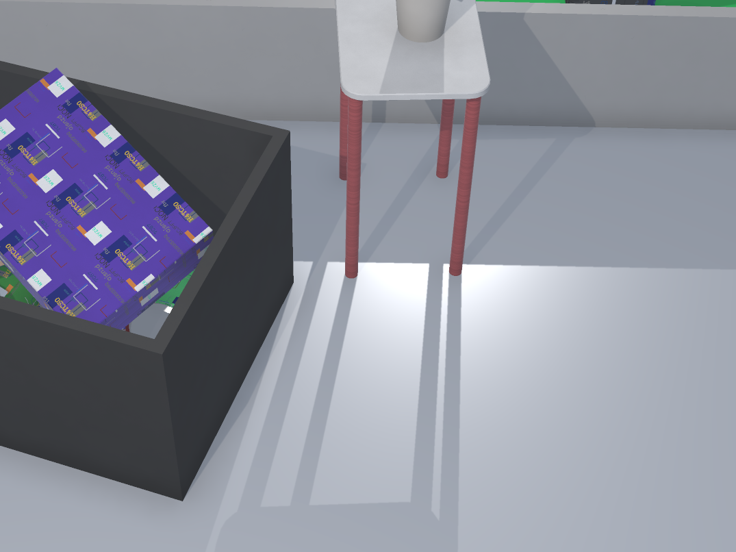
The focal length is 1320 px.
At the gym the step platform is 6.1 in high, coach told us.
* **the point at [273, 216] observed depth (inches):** 51.7
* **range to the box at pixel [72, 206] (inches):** 47.3
